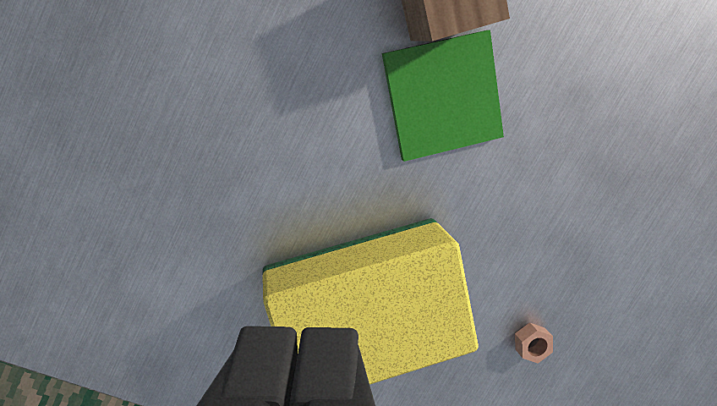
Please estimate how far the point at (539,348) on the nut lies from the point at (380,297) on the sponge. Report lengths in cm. roughly 12.7 cm
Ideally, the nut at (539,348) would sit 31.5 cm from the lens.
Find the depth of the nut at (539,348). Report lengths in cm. roughly 33.9 cm
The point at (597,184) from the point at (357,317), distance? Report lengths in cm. roughly 16 cm
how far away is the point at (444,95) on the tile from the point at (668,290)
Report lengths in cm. roughly 19.6 cm
